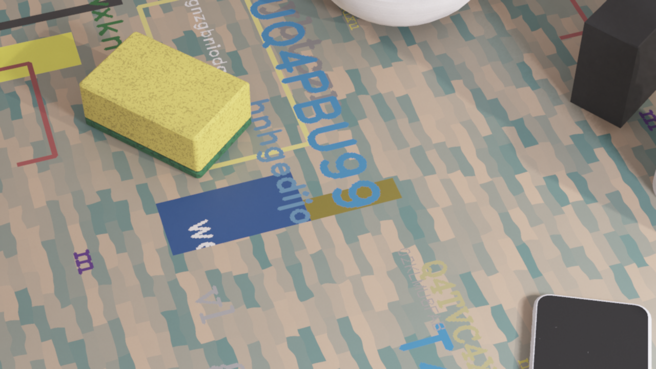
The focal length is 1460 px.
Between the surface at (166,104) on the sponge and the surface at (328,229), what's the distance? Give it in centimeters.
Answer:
13.3 cm
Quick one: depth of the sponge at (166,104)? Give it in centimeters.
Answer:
94.4 cm
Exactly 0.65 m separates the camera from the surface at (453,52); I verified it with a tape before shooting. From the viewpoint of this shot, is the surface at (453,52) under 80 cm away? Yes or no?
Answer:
Yes
